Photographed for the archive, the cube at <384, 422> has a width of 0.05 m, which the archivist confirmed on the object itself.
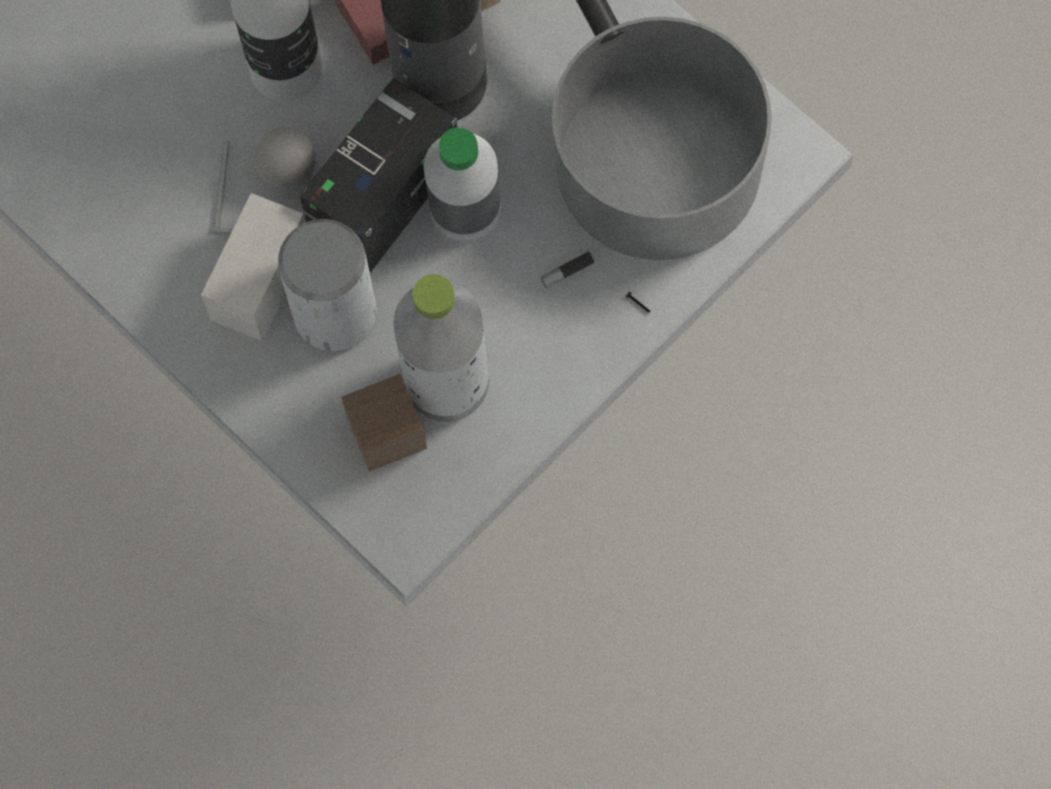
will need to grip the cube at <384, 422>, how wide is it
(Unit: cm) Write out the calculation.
Physical span = 5.0 cm (from the question)
No estimate is needed, so the answer is 5.0 cm.
